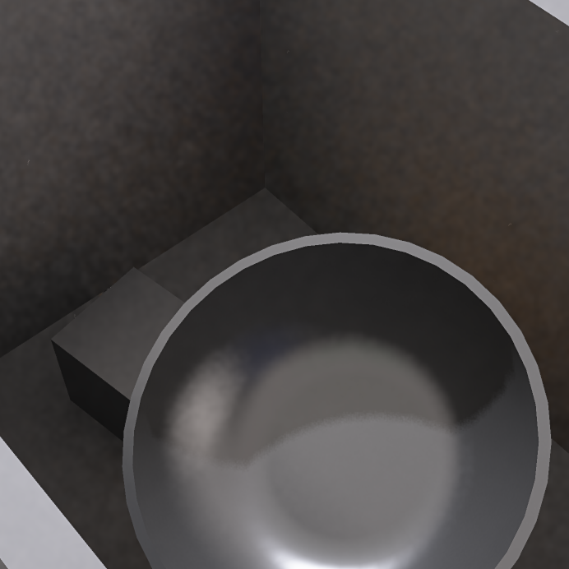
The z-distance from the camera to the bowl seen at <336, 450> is 12 inches.
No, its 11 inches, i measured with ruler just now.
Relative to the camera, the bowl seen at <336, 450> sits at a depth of 11 inches.
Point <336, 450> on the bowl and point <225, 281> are 2 inches apart.
